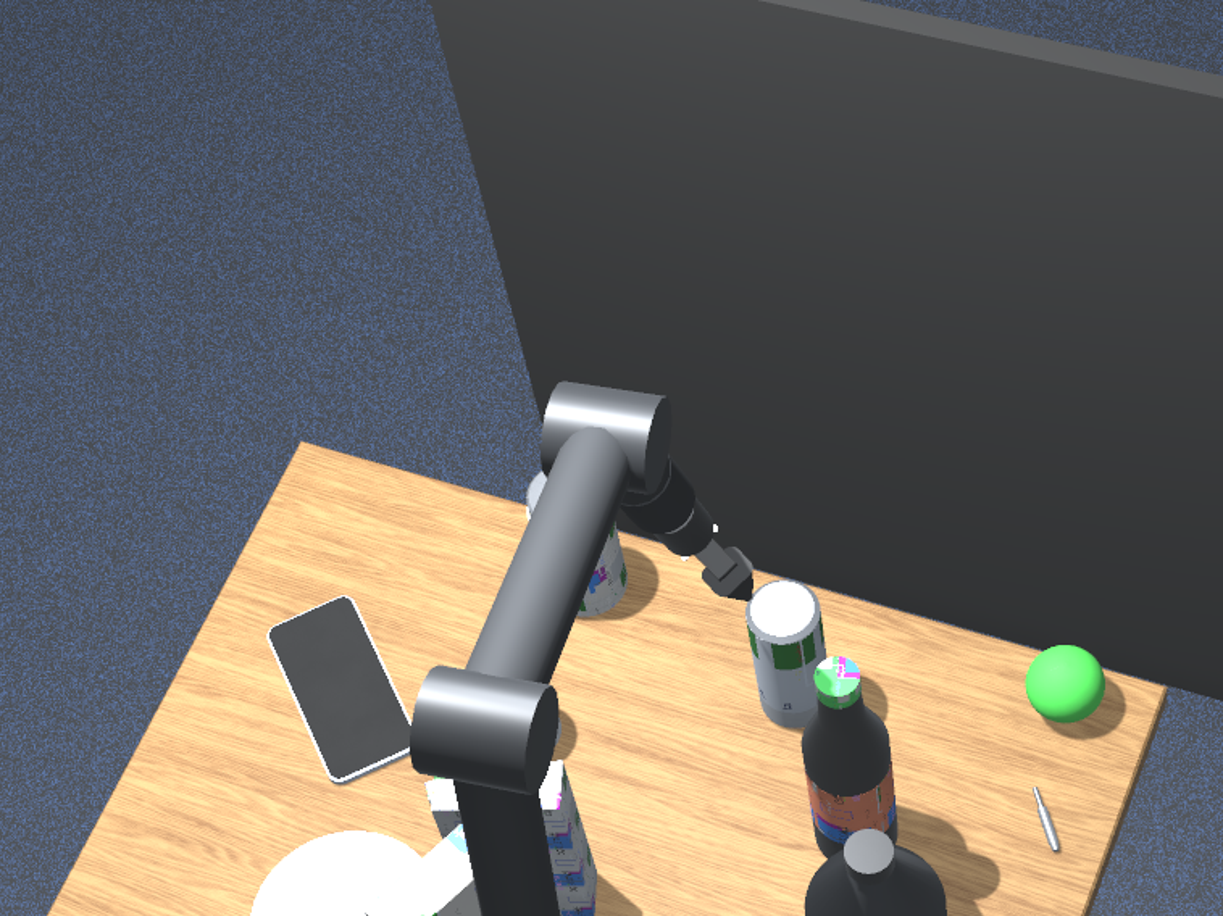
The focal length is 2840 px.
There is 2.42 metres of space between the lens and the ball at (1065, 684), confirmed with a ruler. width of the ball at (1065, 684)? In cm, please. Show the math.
Depth ≈ 242.0 cm (your figure)
Edge pixels: (1026, 683), (1104, 683)
Size in pixels = 1104 − 1026 = 78 px
Physical size = depth × size in pixels / focal length = 242.0 × 78 / 2840 = 6.6 cm
